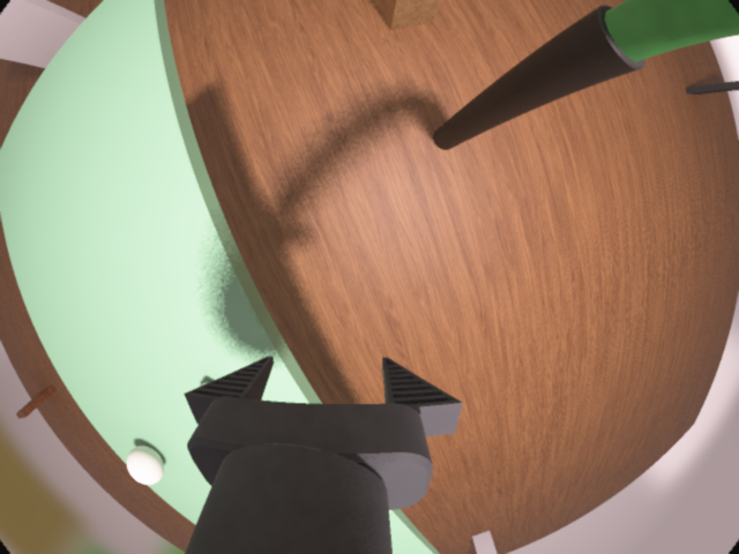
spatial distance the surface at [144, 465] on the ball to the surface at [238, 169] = 99.4 cm
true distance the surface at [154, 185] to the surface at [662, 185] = 214.9 cm
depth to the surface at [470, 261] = 107.1 cm
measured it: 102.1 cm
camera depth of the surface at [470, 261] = 102.1 cm
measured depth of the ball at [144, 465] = 24.8 cm
